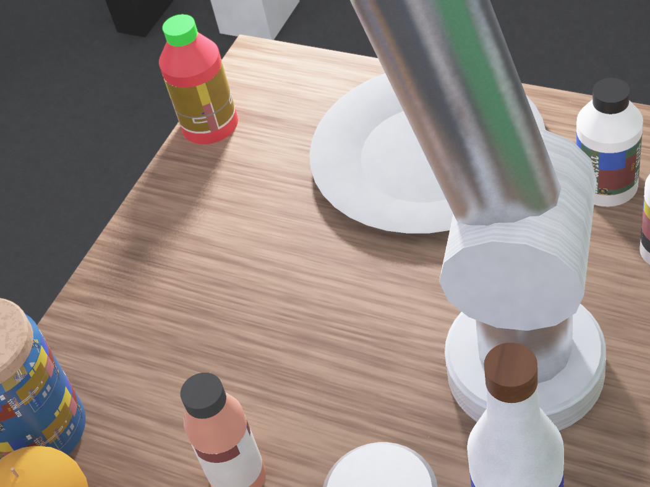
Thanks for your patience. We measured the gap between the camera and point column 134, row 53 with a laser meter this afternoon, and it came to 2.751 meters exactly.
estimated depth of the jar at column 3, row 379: 0.833 meters
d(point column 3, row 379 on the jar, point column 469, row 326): 0.357 meters
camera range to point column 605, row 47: 2.511 meters
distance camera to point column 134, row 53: 2.751 meters
